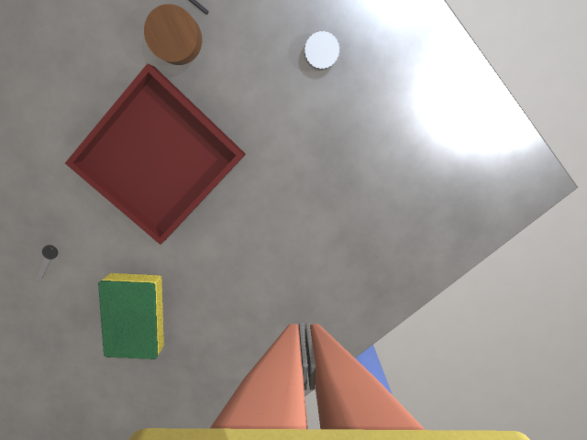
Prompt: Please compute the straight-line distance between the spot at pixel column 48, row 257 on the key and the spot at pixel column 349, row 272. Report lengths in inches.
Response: About 15.2 in, straight-line.

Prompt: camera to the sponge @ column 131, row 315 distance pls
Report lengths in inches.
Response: Estimated at 18.5 in.

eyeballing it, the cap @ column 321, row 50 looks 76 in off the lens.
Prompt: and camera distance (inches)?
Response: Looks like 16.2 in.

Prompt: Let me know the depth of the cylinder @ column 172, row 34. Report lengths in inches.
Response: The depth is 15.8 in.

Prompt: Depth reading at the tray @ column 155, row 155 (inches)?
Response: Looks like 17.7 in.

